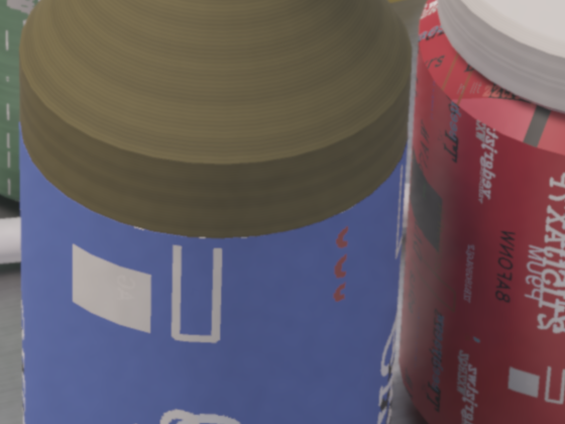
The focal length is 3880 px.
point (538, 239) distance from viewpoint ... 69 centimetres
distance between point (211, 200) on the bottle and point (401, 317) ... 14 centimetres
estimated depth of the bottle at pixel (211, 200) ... 63 centimetres
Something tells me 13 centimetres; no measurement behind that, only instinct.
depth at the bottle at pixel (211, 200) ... 63 centimetres
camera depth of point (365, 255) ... 66 centimetres
